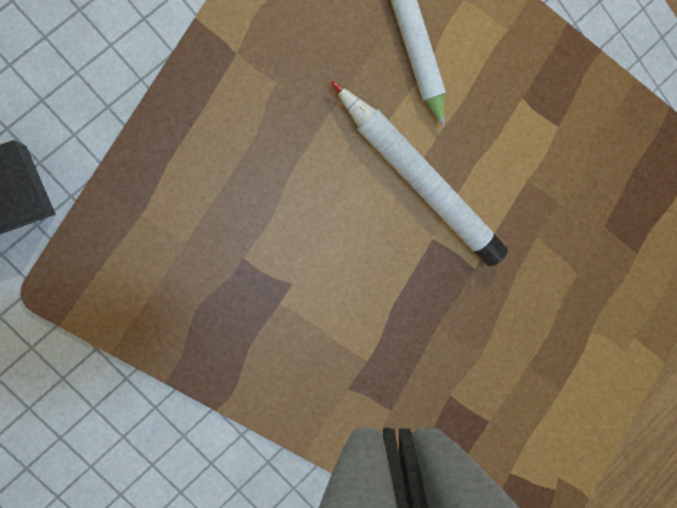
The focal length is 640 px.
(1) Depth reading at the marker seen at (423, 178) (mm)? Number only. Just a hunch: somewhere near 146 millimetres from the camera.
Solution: 371
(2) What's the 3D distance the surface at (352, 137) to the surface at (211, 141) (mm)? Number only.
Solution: 81
